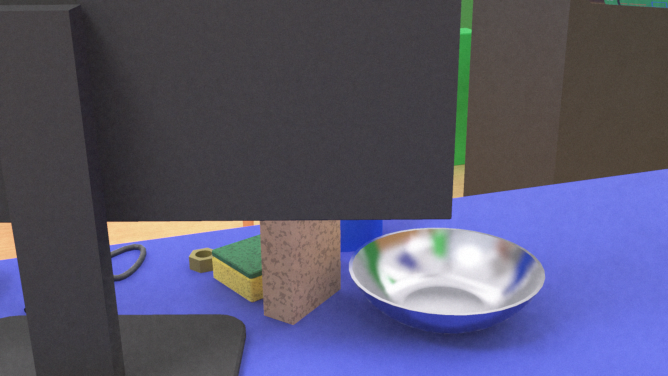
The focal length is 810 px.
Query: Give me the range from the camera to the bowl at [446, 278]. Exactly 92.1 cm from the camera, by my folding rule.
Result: 92.1 cm.
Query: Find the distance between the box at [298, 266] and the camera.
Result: 82.8 cm.
